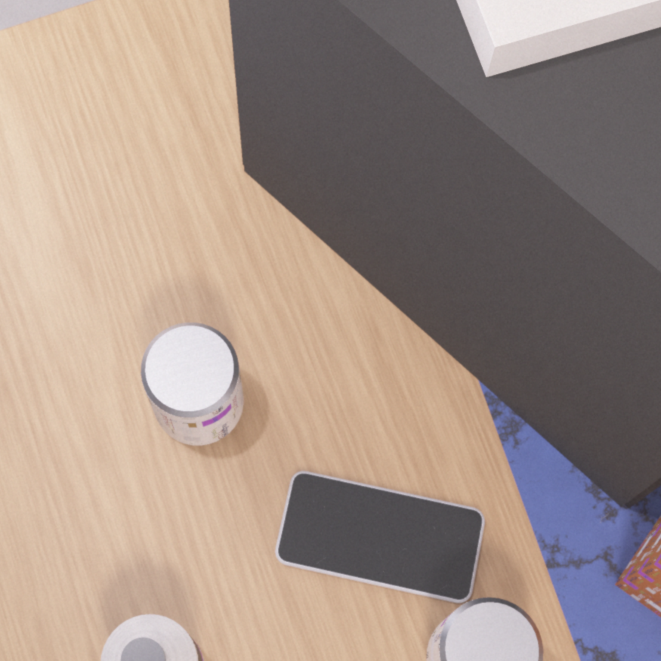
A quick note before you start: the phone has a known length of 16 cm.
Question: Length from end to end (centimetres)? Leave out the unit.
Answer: 16

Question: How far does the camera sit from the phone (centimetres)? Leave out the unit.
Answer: 116.5

